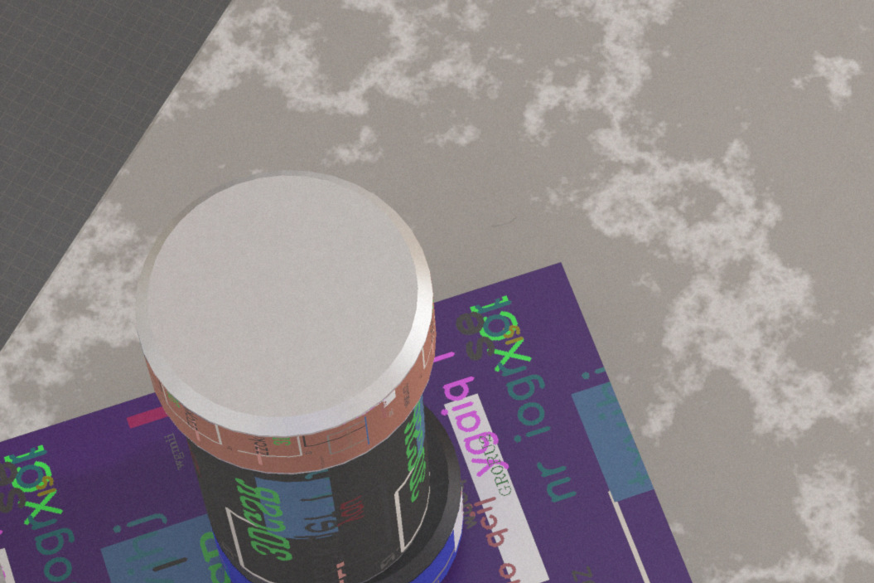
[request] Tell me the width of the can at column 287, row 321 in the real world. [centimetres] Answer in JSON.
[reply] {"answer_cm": 8.4}
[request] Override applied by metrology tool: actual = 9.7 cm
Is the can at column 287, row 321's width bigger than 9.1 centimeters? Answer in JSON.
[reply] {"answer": true}
